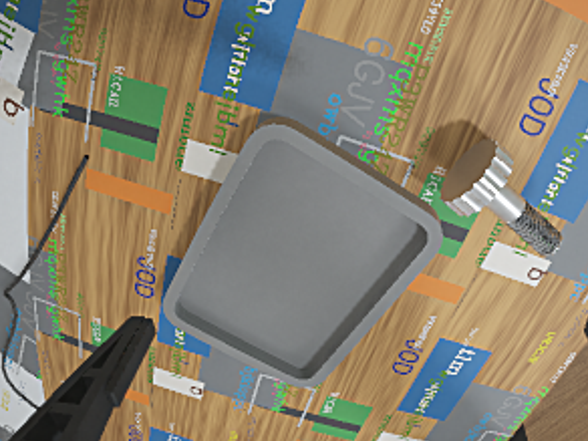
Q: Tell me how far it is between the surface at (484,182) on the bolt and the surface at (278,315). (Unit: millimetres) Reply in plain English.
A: Estimated: 148 millimeters.
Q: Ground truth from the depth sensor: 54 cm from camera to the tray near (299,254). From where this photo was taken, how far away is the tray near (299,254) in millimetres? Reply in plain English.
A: The depth is 540 millimeters.
